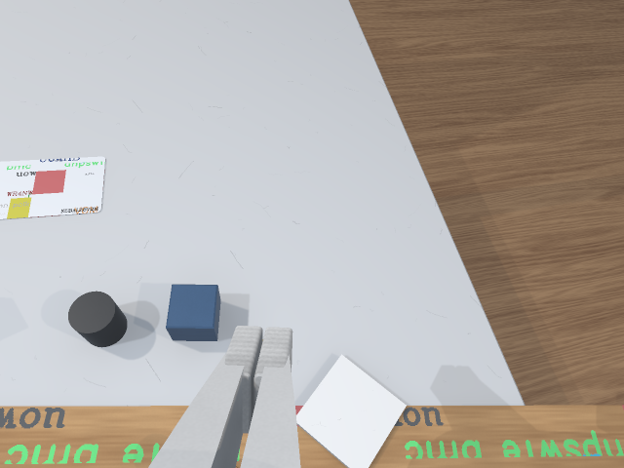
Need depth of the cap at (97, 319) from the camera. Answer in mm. about 265 millimetres
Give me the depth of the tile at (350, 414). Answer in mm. about 276 millimetres
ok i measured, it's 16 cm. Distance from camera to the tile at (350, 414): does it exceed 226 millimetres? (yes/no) no
